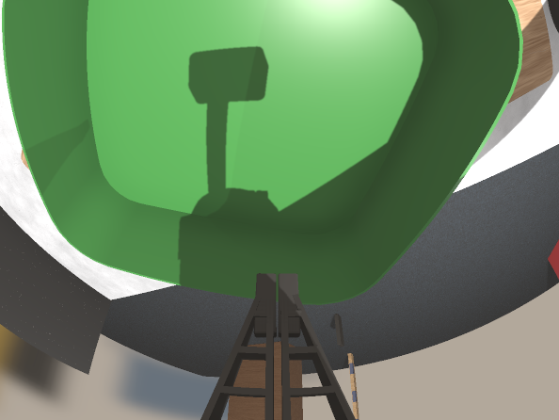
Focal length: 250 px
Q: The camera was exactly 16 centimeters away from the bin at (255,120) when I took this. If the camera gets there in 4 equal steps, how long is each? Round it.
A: 4 centimeters
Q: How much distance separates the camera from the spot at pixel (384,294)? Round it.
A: Roughly 148 centimeters
